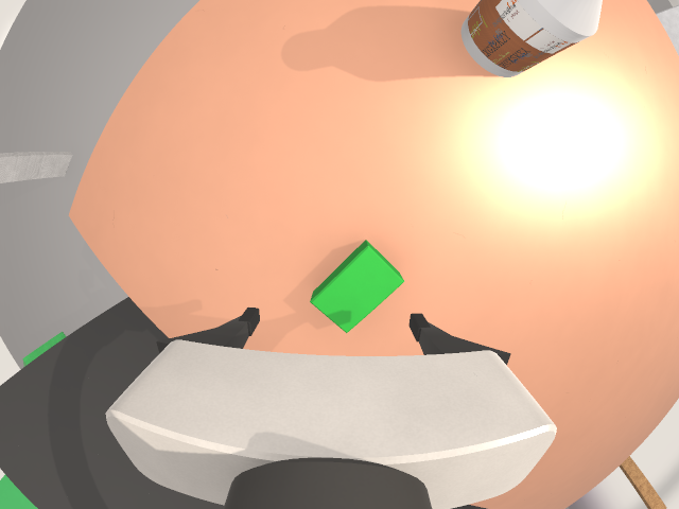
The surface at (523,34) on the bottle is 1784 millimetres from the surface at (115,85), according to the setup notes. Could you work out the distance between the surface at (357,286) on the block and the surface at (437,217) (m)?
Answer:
around 0.084 m
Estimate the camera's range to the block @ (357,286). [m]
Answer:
around 0.196 m
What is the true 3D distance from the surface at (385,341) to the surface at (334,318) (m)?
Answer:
around 0.062 m
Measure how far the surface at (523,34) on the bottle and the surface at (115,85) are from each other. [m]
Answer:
1.784 m
